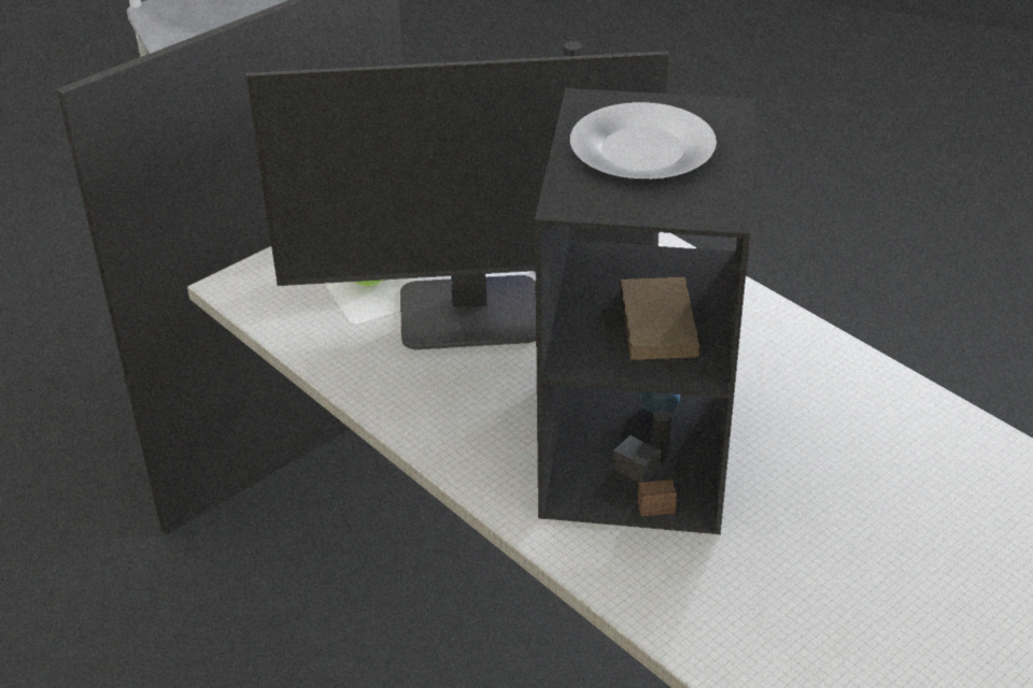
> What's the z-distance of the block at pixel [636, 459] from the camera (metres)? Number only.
2.06
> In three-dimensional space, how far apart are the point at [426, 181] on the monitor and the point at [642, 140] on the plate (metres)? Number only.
0.47
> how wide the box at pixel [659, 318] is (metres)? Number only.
0.09
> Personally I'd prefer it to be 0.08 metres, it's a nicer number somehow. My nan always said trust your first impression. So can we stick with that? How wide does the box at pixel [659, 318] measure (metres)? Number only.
0.09
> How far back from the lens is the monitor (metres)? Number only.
2.22
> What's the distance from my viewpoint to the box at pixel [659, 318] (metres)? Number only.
1.93
